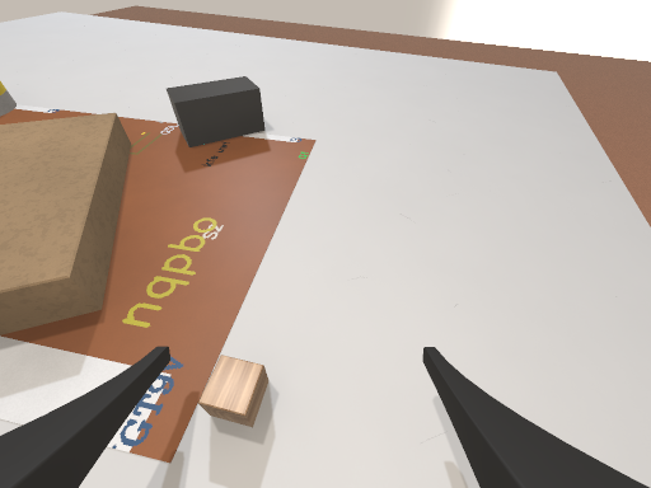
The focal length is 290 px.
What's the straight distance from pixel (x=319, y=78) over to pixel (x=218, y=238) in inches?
about 12 in

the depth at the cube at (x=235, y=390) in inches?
about 4 in

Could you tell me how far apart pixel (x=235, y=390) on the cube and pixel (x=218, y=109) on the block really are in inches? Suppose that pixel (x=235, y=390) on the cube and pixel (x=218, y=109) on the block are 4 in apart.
4 in

